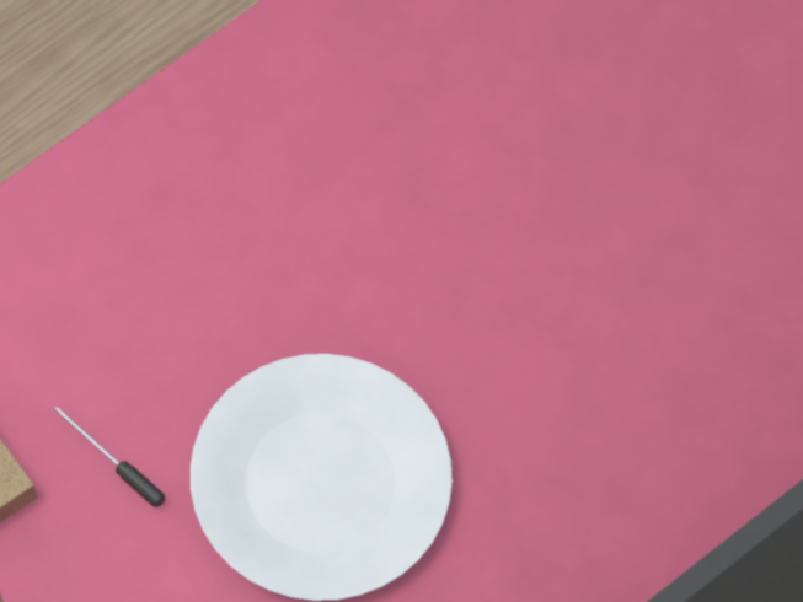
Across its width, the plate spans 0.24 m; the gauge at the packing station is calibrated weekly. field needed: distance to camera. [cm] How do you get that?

Real span ~ 24.0 cm (your figure)
Edges: (191, 476), (450, 476)
Apparent span = 450 - 191 = 259 px
Focal length ~ 2530 px
Distance = focal length * real span / apparent span = 2530 * 24.0 / 259 = 234.4 cm
